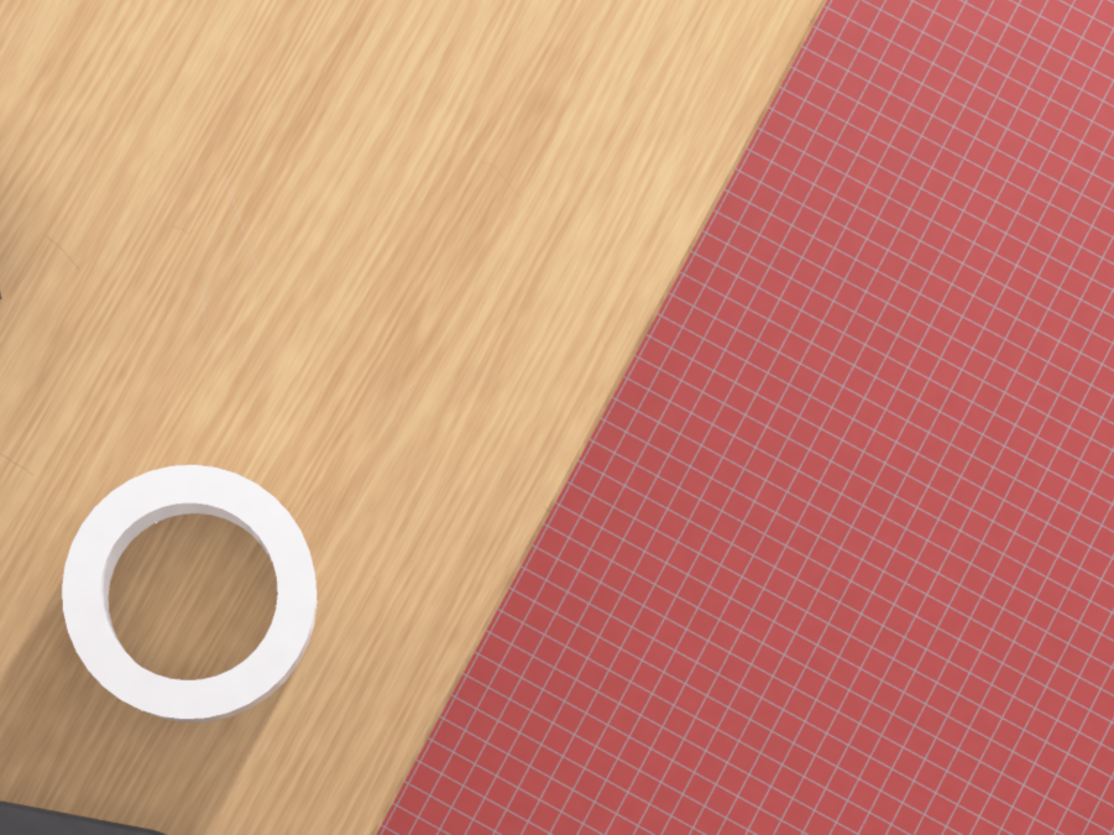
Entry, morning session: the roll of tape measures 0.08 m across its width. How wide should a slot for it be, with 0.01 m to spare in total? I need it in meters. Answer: 0.09 m
